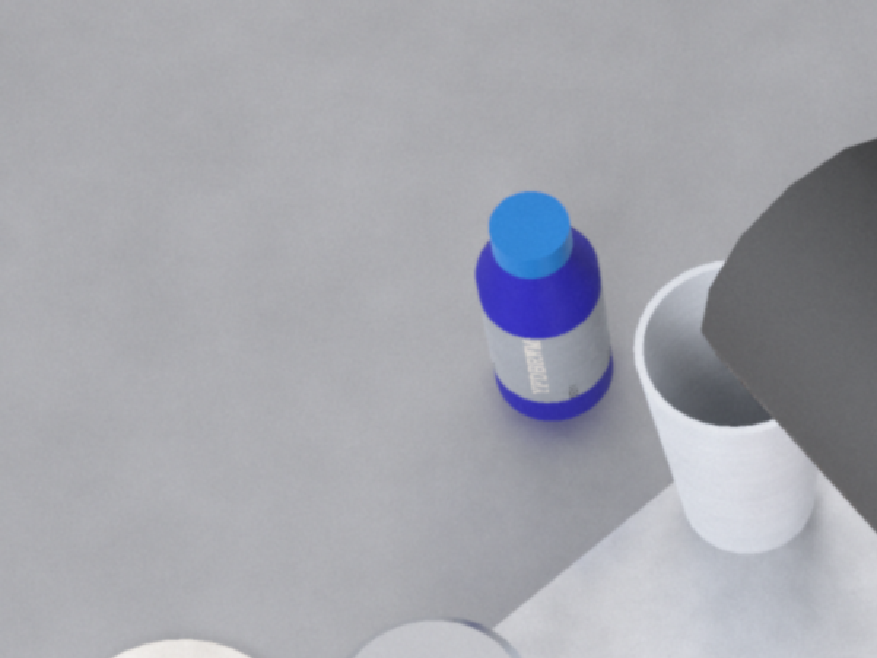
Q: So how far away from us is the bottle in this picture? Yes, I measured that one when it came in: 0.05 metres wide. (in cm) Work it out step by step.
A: Physical span = 5.0 cm (your figure)
Opposite edges: (483, 315), (602, 295)
Span in pixels = √((602 − 483)² + (315 − 295)²) = 121 px
Focal length ≈ 3850 px
Depth = focal length × physical span / span in pixels = 3850 × 5.0 / 121 = 159.1 cm
